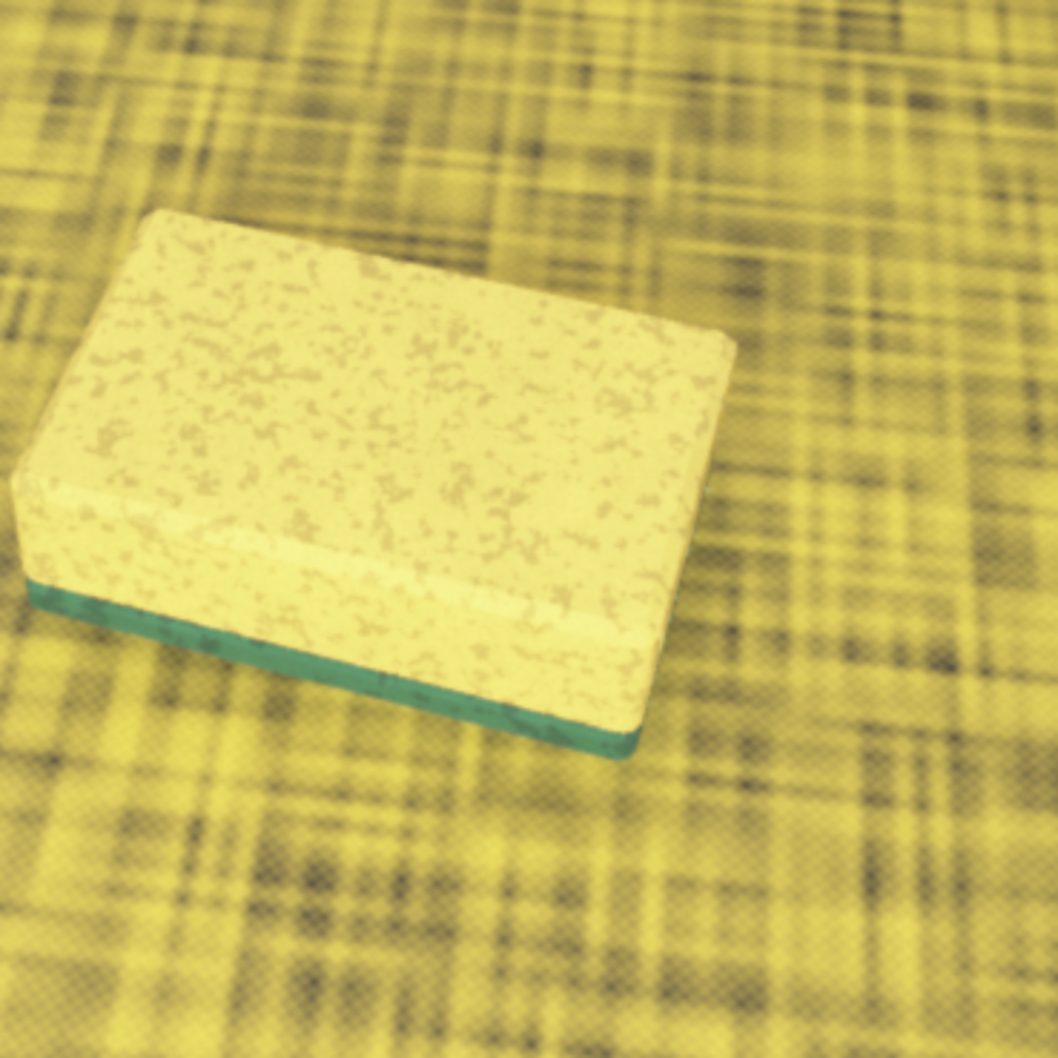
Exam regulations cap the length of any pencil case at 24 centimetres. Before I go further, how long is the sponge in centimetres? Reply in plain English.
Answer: The longest visible dimension of the sponge is 8.8 centimeters.
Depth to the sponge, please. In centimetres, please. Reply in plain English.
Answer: The camera is separated from the sponge by 31.4 centimeters.
